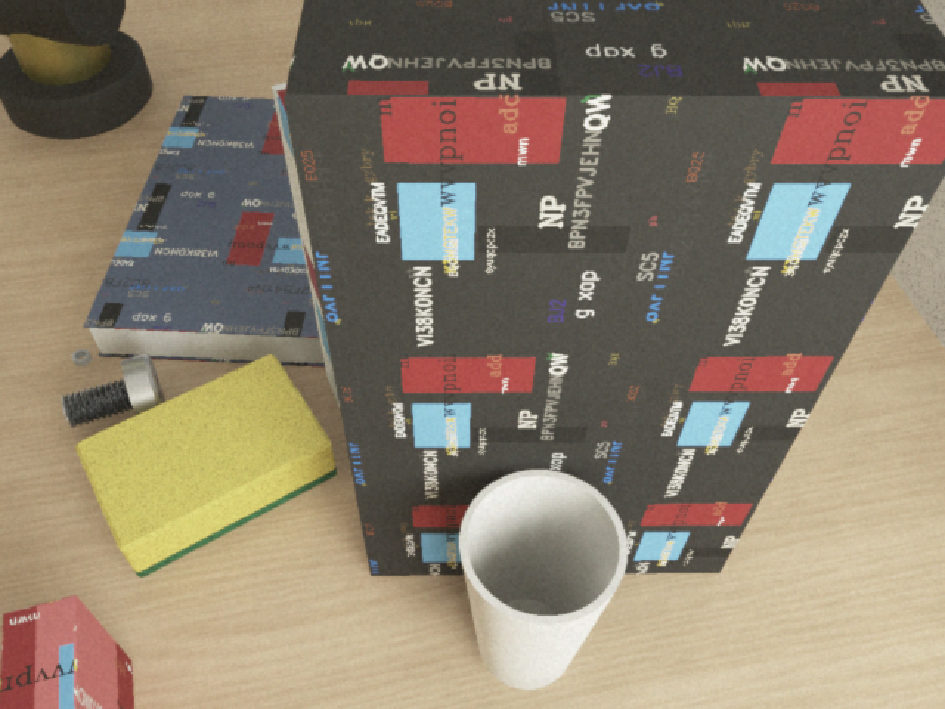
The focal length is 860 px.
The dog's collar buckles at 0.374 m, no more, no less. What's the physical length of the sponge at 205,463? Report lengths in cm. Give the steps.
Distance ≈ 44.4 cm
Edges: (103, 513), (309, 410)
Apparent span = √((309 − 103)² + (513 − 410)²) = 230 px
Real span = distance × apparent span / focal length = 44.4 × 230 / 860 = 11.9 cm
